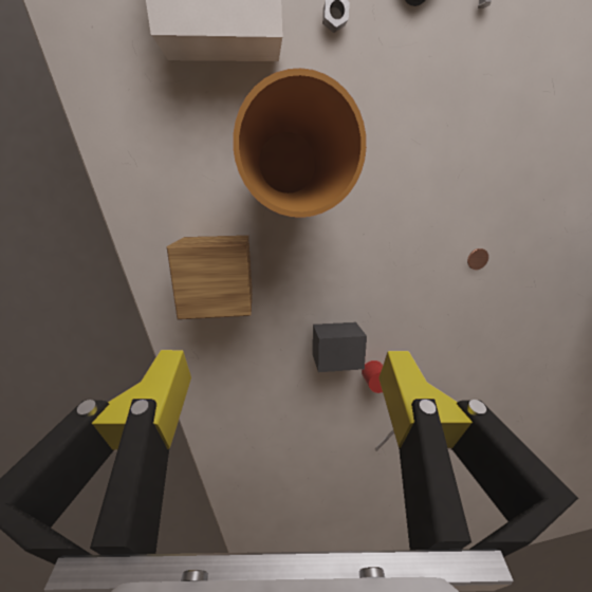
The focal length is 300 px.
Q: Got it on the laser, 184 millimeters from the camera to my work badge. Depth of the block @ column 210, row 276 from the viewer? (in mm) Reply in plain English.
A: Along the camera's viewing axis, the block @ column 210, row 276 is 203 millimeters out.
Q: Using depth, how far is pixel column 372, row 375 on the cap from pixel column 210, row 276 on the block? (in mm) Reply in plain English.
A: The segment joining pixel column 372, row 375 on the cap and pixel column 210, row 276 on the block has a length of 173 millimeters.
